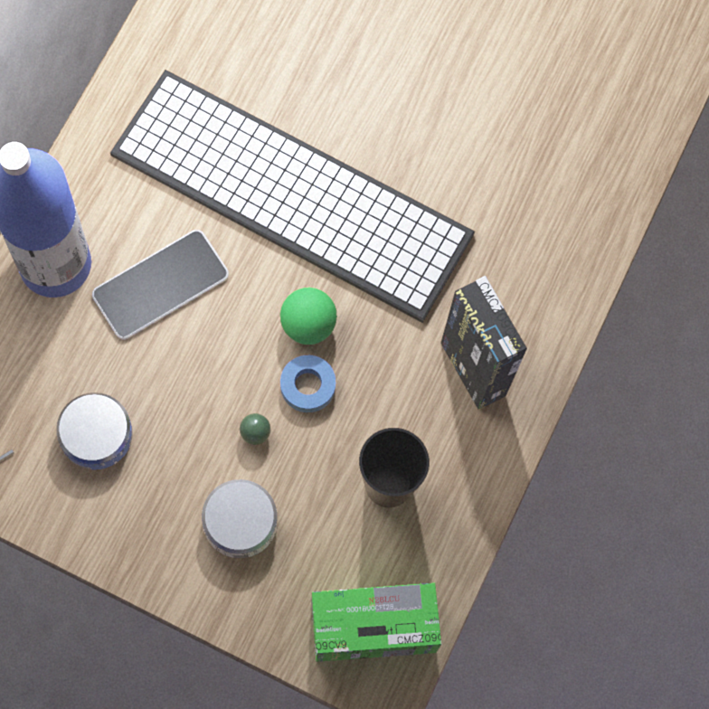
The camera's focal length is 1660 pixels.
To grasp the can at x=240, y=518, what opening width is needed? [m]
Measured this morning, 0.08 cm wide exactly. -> I think there's been a mix-up: it looks like 0.08 m, not 0.08 cm.
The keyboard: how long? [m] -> About 0.43 m
